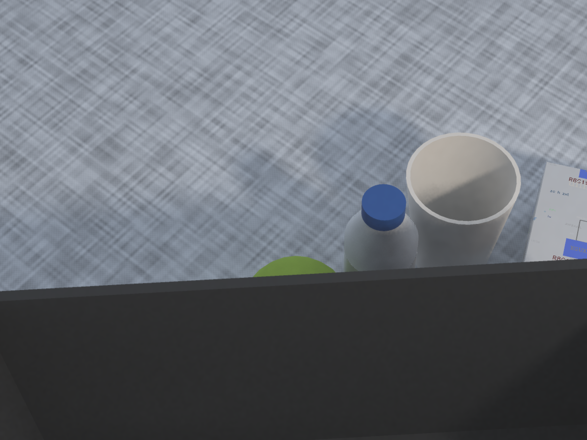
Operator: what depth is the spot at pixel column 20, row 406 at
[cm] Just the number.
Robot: 73.8
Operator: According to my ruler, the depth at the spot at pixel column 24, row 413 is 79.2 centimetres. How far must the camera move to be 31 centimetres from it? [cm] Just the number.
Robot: 48.2
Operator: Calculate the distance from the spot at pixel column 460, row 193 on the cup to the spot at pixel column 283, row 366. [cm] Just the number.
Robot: 25.8
